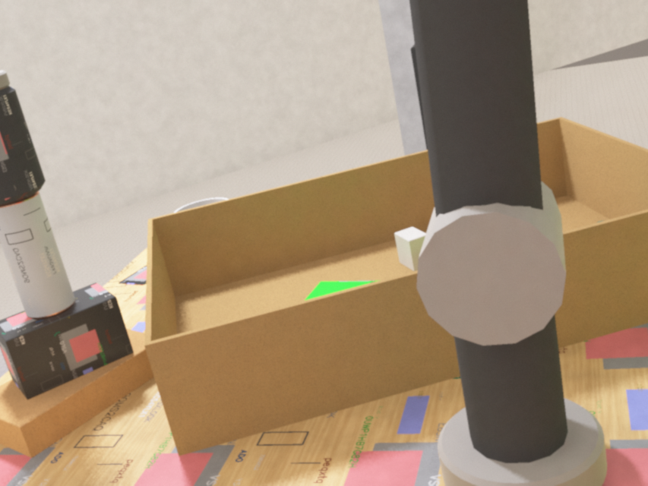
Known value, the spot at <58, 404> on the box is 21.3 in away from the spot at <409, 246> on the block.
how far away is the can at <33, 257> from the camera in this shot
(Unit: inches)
39.5
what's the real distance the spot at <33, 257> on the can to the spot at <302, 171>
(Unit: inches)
154.1
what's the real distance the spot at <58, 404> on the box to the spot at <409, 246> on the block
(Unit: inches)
21.3
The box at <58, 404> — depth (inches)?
39.3
